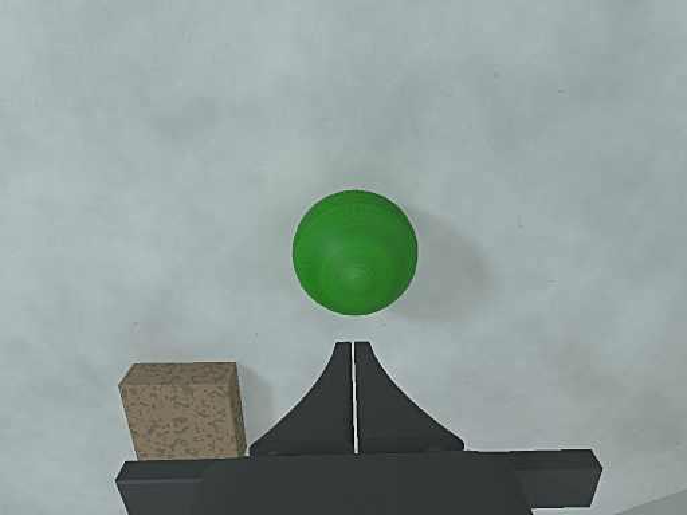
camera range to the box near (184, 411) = 278 mm
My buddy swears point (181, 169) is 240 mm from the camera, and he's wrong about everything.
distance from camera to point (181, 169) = 242 mm
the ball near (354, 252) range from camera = 194 mm
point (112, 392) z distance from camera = 302 mm
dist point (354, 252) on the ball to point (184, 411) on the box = 172 mm
